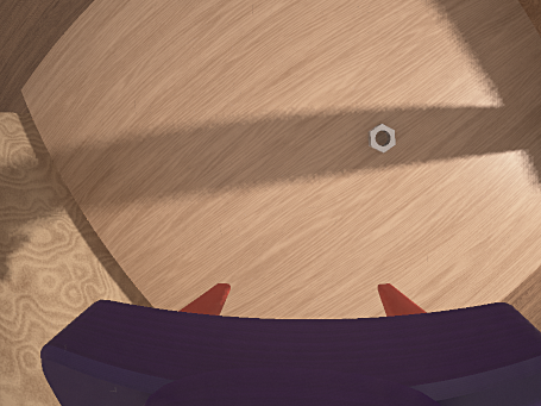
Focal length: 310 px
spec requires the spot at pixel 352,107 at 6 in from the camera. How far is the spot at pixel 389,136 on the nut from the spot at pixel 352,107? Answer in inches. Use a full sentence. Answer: A straight line from the spot at pixel 389,136 on the nut to the spot at pixel 352,107 would be 2.4 in long.
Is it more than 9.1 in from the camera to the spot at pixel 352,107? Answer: yep
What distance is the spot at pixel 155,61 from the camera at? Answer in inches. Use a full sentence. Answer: Seen from the camera, the spot at pixel 155,61 lies at a depth of 15.3 in.
